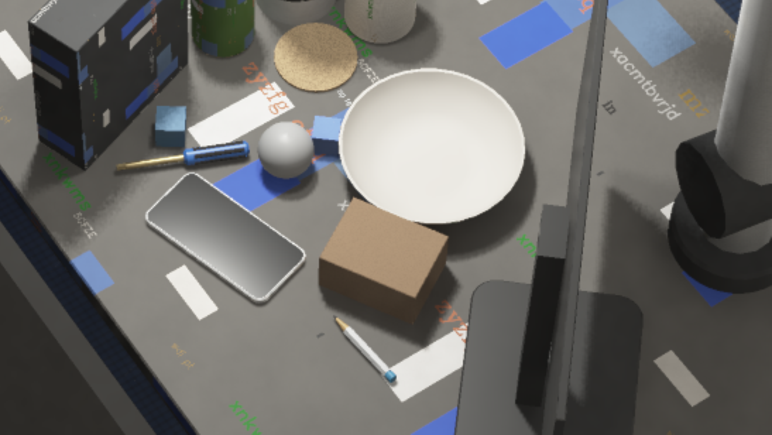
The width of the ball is 0.06 meters.
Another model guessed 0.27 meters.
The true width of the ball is 0.06 meters.
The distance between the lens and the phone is 3.11 meters.
